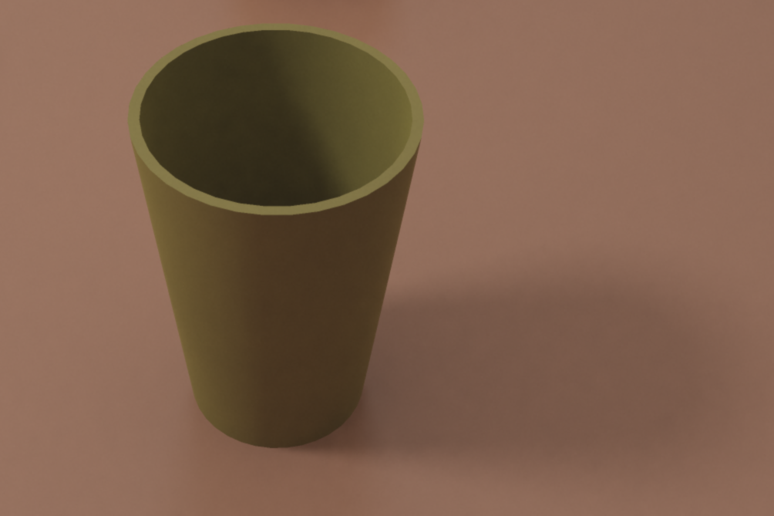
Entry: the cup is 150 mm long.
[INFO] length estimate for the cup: 150 mm
